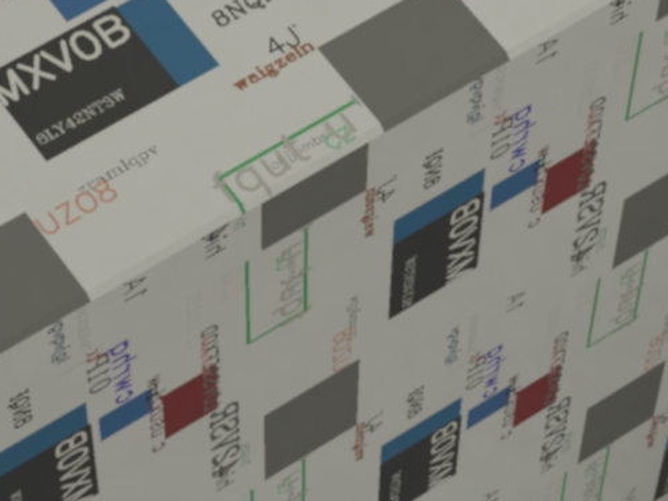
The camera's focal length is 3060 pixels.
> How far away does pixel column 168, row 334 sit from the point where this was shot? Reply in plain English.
Depth: 33 centimetres.
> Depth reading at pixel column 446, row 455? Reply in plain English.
I'd estimate 40.4 centimetres.
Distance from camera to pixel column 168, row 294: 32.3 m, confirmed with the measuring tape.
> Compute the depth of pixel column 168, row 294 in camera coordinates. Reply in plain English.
Roughly 32.3 centimetres. The 32.3 m figure must have the wrong number or unit.
